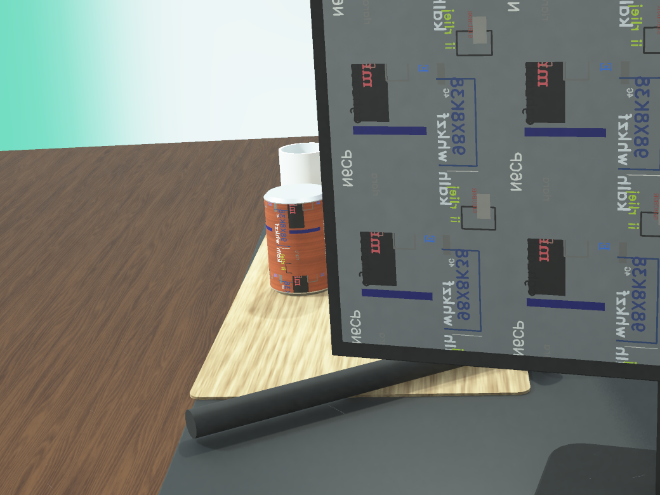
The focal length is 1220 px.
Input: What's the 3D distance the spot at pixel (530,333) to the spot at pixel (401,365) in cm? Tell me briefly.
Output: Around 25.5 centimetres.
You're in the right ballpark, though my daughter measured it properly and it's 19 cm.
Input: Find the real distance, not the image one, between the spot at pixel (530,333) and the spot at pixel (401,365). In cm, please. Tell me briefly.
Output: Using the given value, 19 centimetres.
